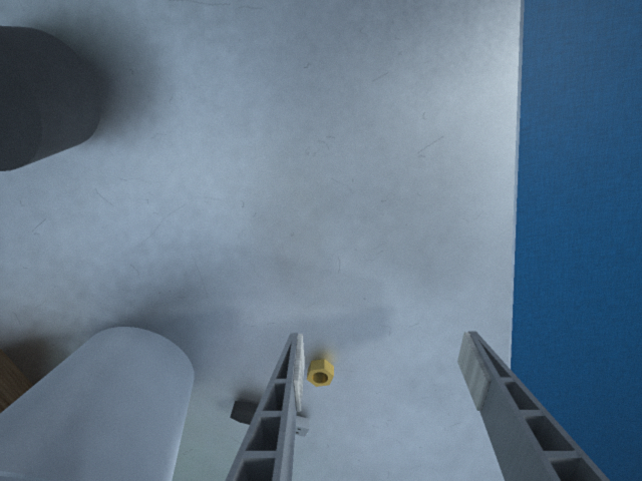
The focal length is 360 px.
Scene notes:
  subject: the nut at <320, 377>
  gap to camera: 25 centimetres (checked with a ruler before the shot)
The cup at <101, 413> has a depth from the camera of 18 centimetres.
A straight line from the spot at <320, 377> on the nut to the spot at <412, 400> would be 7 centimetres long.
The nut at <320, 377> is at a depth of 25 centimetres.
